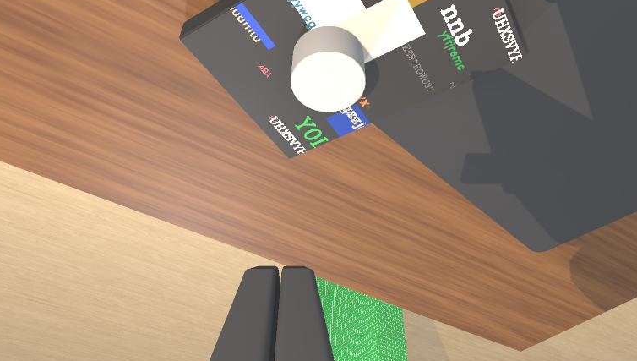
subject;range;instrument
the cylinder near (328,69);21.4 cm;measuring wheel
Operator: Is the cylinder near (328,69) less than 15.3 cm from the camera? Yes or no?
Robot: No
